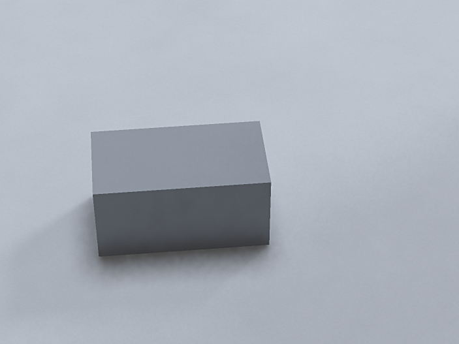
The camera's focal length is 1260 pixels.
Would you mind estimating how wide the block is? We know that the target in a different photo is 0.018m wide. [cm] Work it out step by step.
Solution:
Distance from the camera ≈ 41.8 cm
Endpoints: (92, 194), (270, 182)
Size in the image = √((270 - 92)² + (194 - 182)²) = 178 px
Physical size = distance from the camera × size in the image / focal length = 41.8 × 178 / 1260 = 5.9 cm
